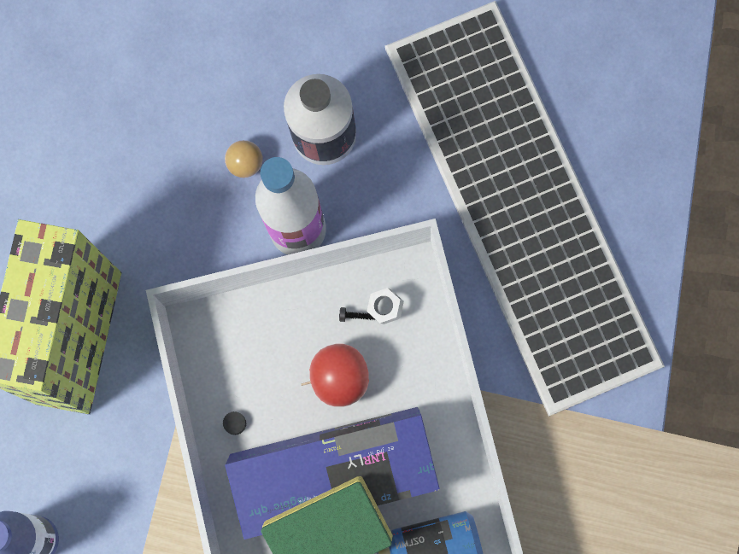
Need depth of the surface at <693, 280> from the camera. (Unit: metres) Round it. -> 2.5
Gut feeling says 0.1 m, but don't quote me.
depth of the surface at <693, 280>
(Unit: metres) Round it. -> 2.5
